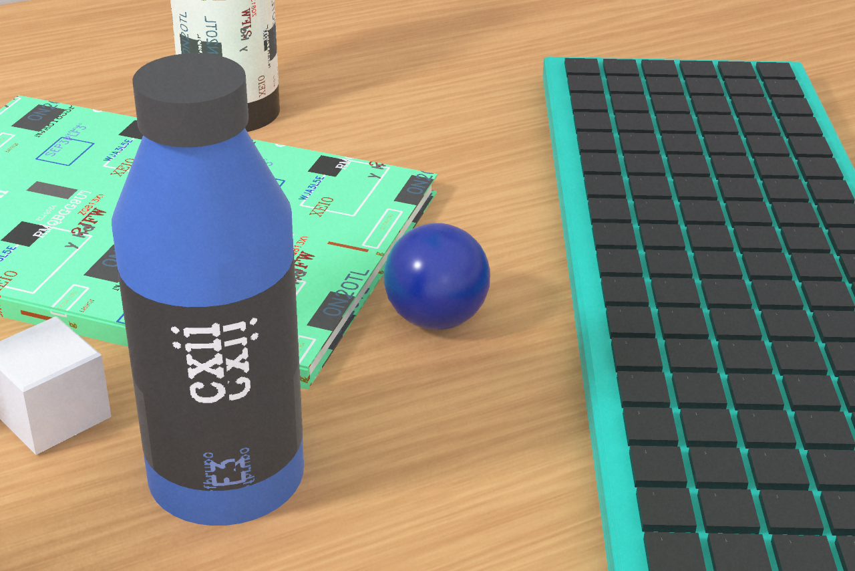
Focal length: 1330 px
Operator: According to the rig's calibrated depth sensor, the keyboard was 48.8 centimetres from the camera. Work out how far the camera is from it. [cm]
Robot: The camera is 48.8 centimetres from the keyboard.
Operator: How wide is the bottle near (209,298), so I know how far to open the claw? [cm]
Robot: 5 centimetres
